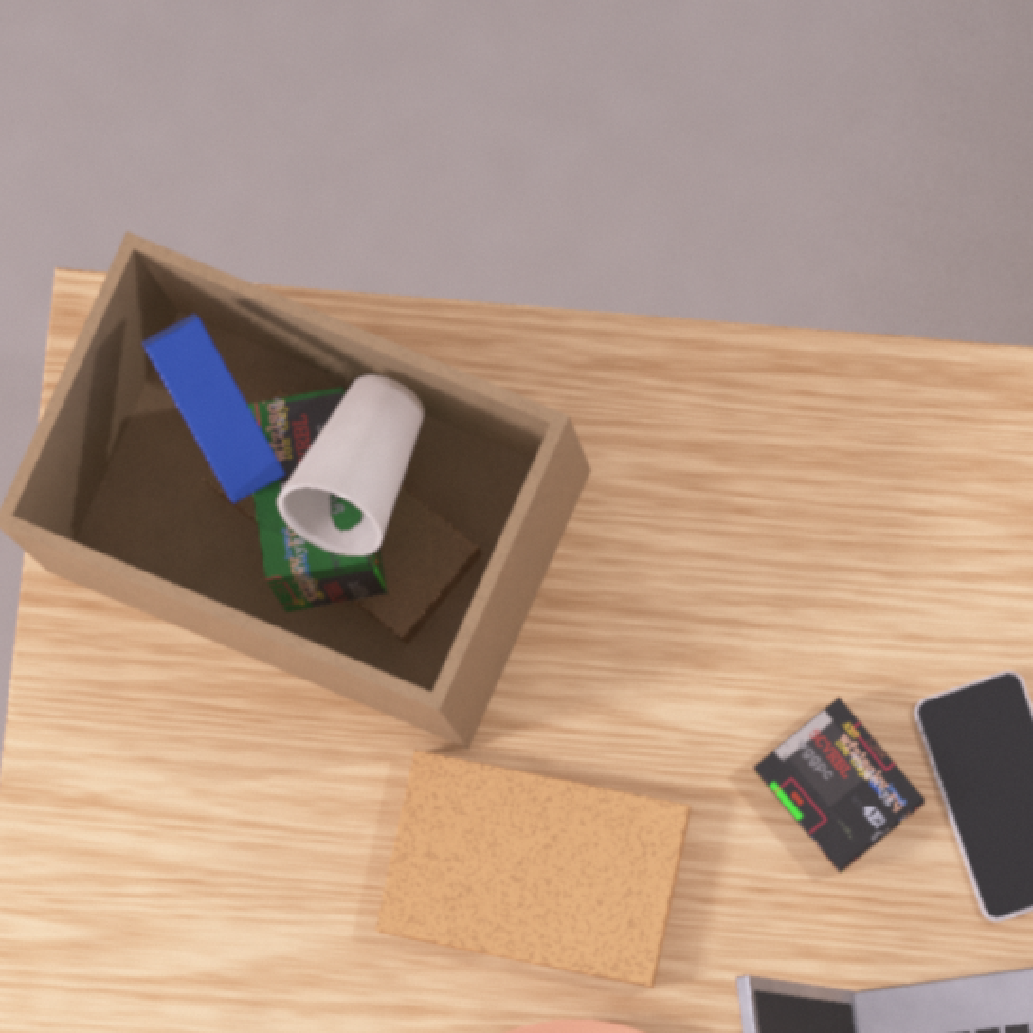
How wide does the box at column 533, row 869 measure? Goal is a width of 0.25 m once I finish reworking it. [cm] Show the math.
Depth ≈ 299.1 cm
Opposite edges: (515, 960), (551, 778)
Size in the image = √((551 − 515)² + (960 − 778)²) = 186 px
Focal length ≈ 4650 px
Real size = depth × size in the image / focal length = 299.1 × 186 / 4650 = 12.0 cm
